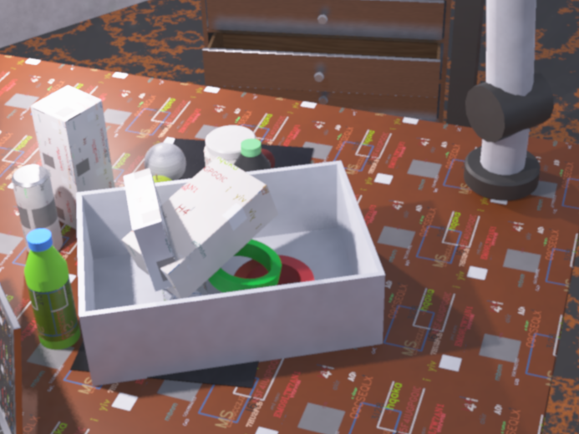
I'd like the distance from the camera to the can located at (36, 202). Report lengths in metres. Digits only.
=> 1.49
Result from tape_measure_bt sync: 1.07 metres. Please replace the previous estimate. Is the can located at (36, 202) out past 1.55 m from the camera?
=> no
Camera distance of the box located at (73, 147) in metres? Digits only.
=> 1.08
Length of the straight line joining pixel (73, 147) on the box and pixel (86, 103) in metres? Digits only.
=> 0.05
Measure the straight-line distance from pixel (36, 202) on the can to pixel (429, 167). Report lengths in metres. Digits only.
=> 0.45
